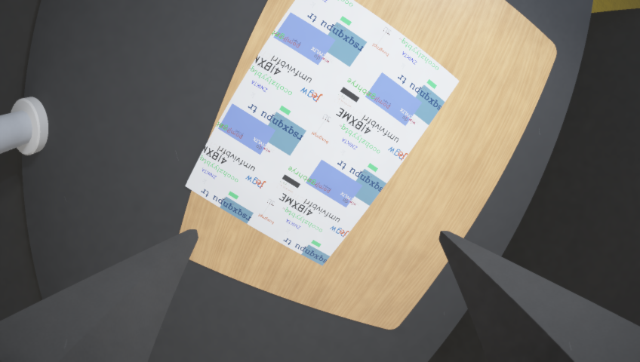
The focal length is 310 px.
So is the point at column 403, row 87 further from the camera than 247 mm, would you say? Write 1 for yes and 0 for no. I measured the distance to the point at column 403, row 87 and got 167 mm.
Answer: 0
